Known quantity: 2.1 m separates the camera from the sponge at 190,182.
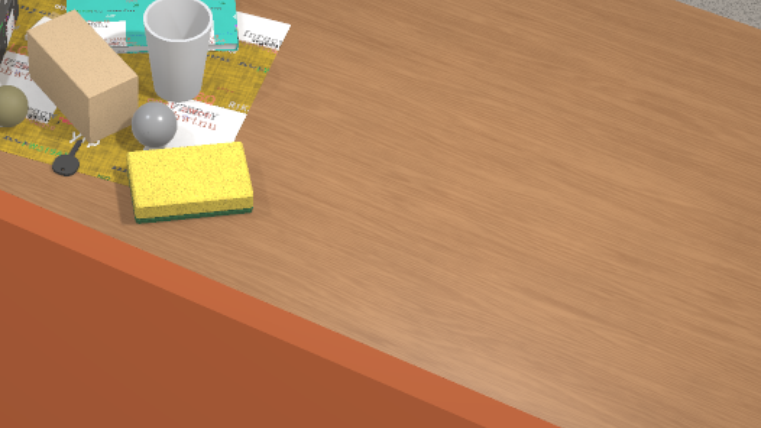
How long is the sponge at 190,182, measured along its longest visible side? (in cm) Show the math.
Depth ≈ 210.0 cm (your figure)
Edges: (130, 188), (250, 176)
Apparent size = sqrt((250 - 130)^2 + (188 - 176)^2) = 121 px
Focal length ≈ 2080 px
Physical size = depth * apparent size / focal length = 210.0 * 121 / 2080 = 12.2 cm
